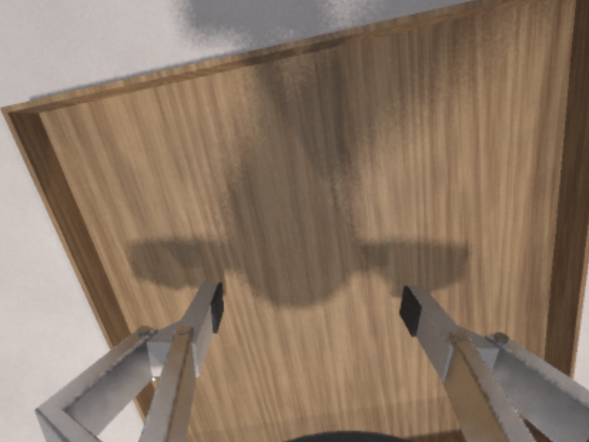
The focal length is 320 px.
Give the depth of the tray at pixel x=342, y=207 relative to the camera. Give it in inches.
6.4 in
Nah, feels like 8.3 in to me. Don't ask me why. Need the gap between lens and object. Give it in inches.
6.4 in
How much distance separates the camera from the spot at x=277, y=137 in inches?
6 in
